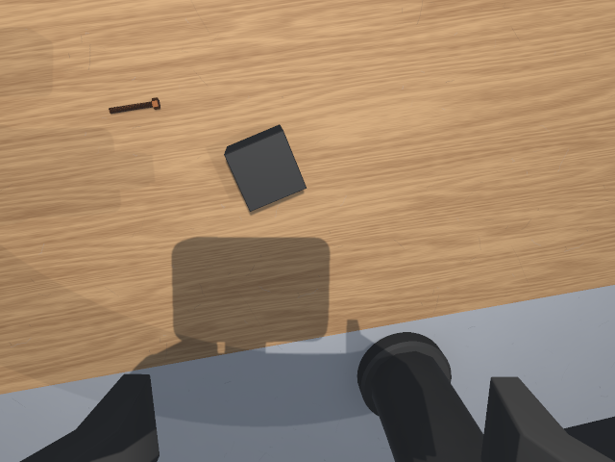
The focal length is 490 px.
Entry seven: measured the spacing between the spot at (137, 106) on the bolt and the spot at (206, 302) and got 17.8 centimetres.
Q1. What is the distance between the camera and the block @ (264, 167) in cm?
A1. Roughly 36.2 centimetres.

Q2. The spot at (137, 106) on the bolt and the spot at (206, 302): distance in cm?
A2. 17.8 centimetres.

